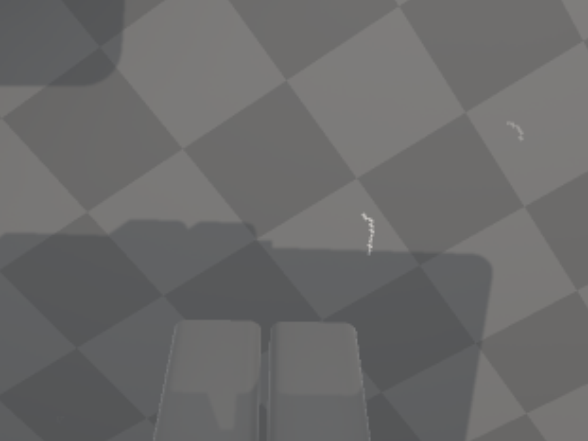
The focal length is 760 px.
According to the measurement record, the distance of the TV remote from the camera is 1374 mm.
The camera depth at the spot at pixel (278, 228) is 134 mm.
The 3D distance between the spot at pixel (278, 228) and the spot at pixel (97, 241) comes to 32 mm.
